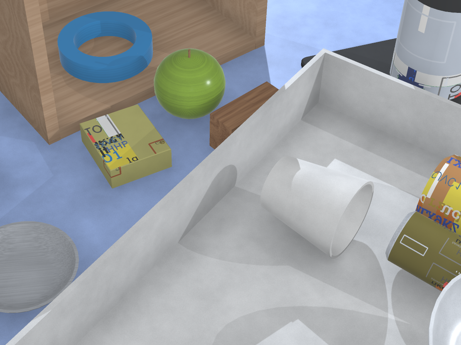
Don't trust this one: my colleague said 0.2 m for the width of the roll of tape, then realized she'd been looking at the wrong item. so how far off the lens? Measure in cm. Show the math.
Actual size ~ 11.1 cm
Edge pixels: (59, 51), (152, 42)
Apparent size = sqrt((152 - 59)**2 + (51 - 42)**2) = 93 px
Focal length ~ 820 px
Depth = focal length * actual size / apparent size = 820 * 11.1 / 93 = 97.9 cm
